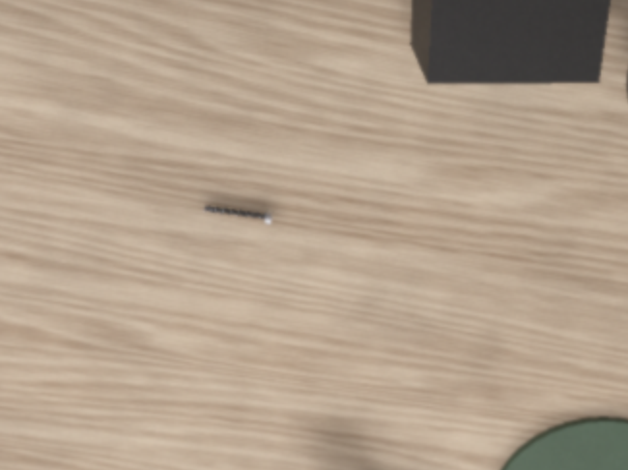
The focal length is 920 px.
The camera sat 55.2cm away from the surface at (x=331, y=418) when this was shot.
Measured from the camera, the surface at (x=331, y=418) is 55.2cm away.
